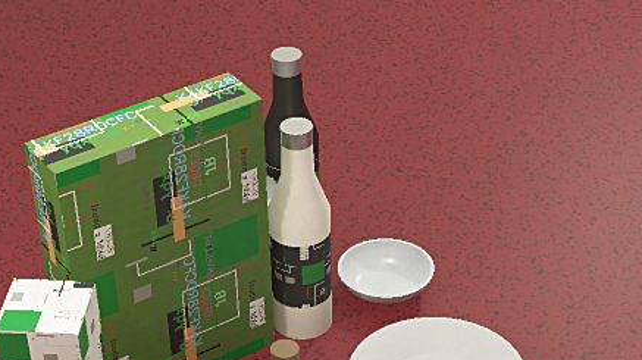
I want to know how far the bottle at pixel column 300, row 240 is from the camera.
About 144 centimeters

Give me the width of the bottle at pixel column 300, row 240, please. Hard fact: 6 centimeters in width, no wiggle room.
6 centimeters

